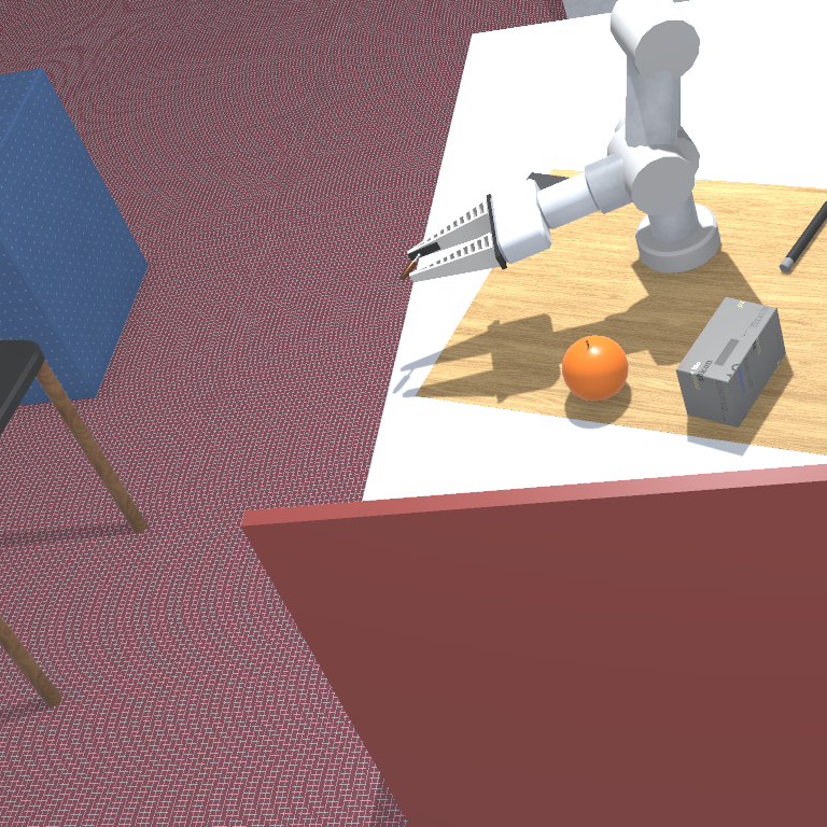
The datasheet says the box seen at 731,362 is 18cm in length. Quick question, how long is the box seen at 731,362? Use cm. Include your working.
Real span = 18.0 cm (as stated)
There's nothing to calculate: the length is 18.0 cm.
